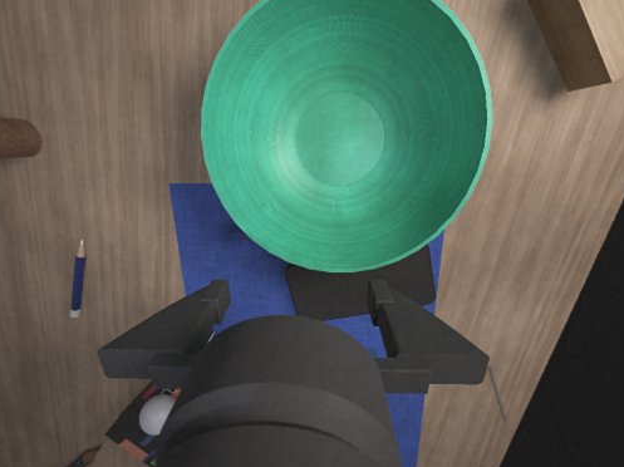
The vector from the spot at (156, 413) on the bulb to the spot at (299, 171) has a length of 0.28 m.
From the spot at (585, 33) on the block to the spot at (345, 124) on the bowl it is 0.172 m.
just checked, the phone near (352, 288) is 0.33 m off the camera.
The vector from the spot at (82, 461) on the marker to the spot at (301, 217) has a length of 0.504 m.
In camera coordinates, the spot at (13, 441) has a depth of 0.469 m.
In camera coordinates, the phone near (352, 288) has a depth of 0.33 m.
